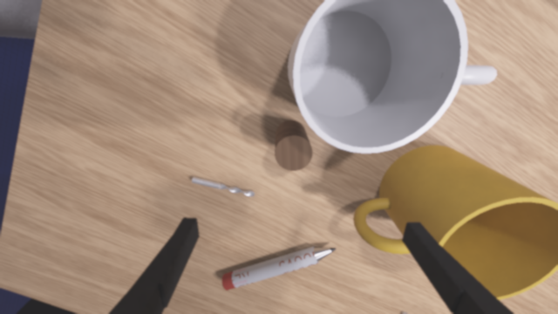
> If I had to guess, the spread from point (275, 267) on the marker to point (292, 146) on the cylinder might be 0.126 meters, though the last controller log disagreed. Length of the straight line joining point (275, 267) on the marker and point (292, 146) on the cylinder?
About 0.148 meters
